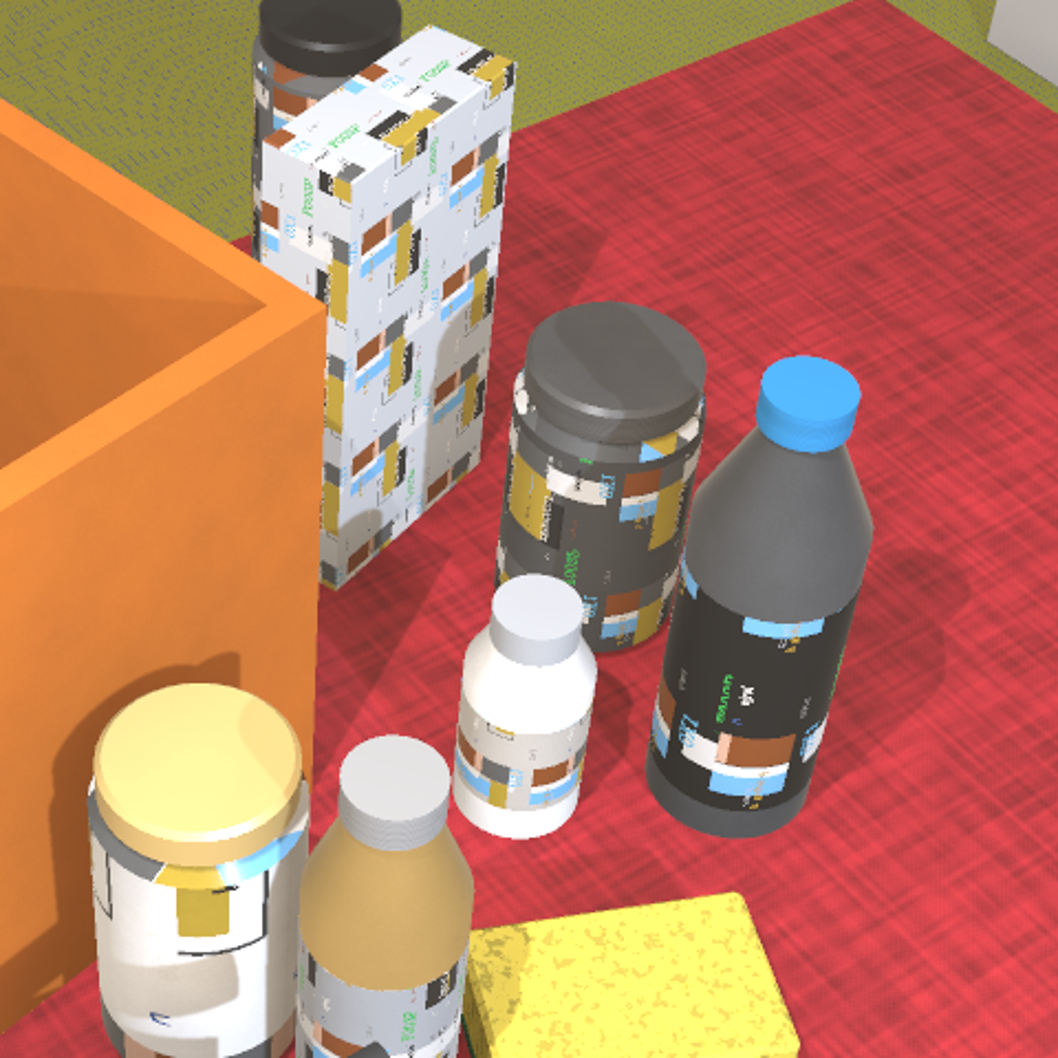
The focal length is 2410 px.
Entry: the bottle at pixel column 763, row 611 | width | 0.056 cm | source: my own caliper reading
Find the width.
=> It looks closer to 0.056 m, so I'd double-check that 0.056 cm.
